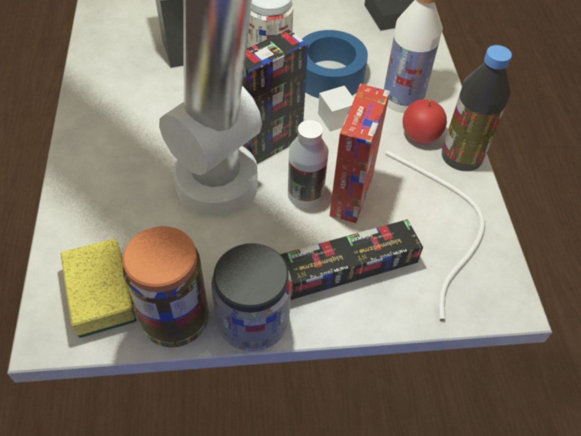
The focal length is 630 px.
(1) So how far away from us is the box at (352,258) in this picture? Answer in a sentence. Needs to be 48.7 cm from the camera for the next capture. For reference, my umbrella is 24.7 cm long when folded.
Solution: Relative to the camera, the box at (352,258) sits at a depth of 76.8 cm.
